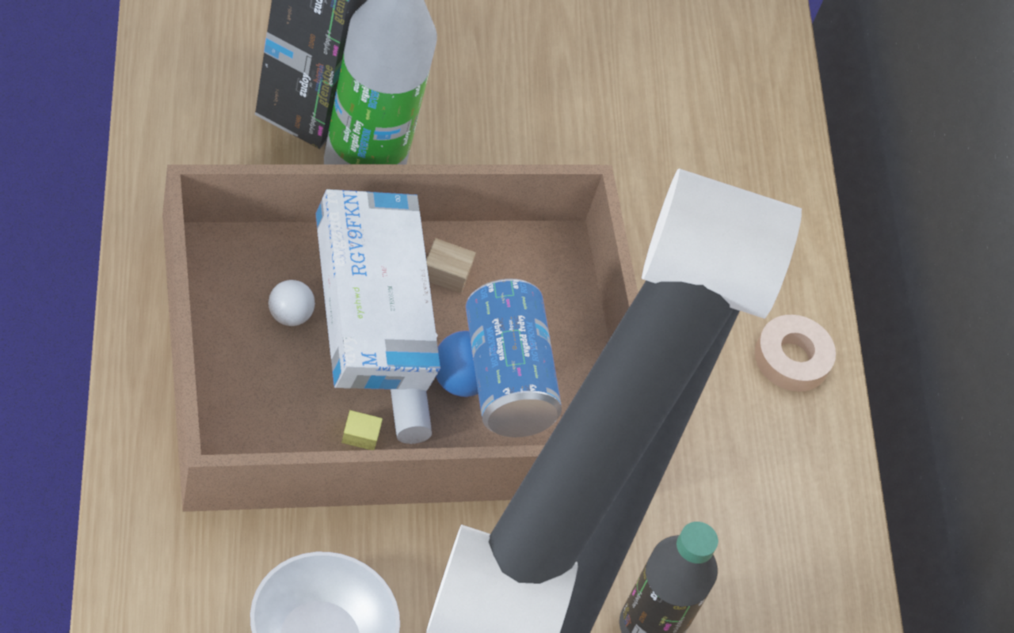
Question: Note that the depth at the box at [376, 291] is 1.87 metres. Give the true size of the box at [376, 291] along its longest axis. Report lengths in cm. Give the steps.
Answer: Distance from the camera = 187.0 cm, as given
Edges: (367, 192), (388, 389)
Size in pixels = sqrt((388 - 367)^2 + (389 - 192)^2) = 198 px
Focal length: about 2180 px
Actual size = distance from the camera * size in pixels / focal length = 187.0 * 198 / 2180 = 17.0 cm
